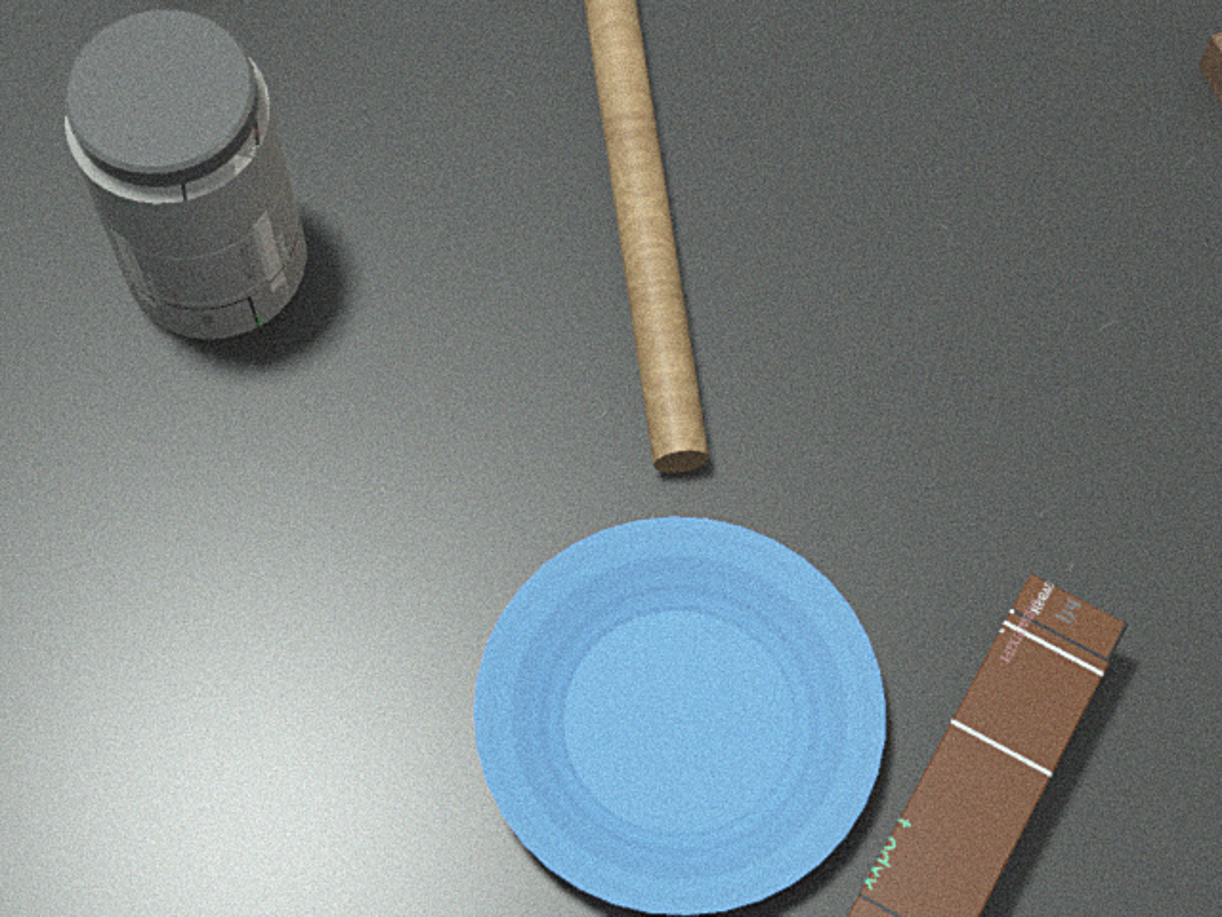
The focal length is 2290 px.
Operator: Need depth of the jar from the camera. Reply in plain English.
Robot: 90.8 cm or so.
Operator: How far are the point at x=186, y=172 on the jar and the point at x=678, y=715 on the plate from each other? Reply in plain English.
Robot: ~30.4 cm
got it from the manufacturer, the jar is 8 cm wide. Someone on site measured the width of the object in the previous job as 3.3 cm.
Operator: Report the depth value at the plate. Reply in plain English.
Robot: The depth is 94.7 cm.
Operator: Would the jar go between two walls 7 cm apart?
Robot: nope
